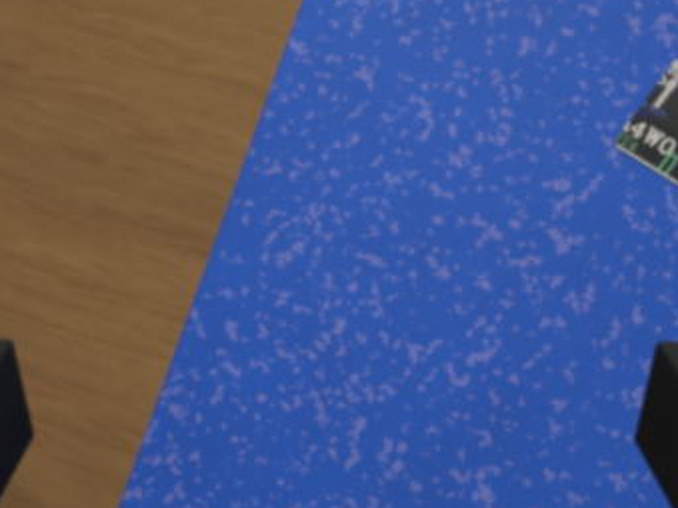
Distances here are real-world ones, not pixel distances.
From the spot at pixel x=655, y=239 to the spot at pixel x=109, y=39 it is 48.2 inches.
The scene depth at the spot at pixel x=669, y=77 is 15.6 inches.
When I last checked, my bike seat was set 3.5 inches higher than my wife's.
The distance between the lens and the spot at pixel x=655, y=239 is 15 inches.
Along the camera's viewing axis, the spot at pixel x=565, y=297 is 14.9 inches out.
